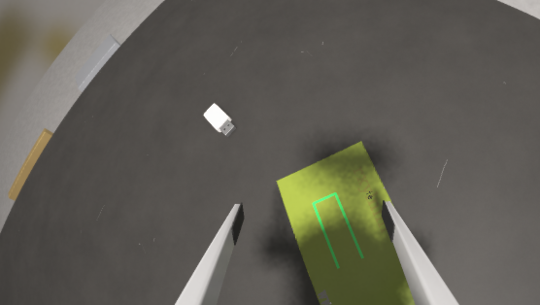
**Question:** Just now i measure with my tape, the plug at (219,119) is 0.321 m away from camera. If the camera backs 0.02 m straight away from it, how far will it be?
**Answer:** 0.341 m

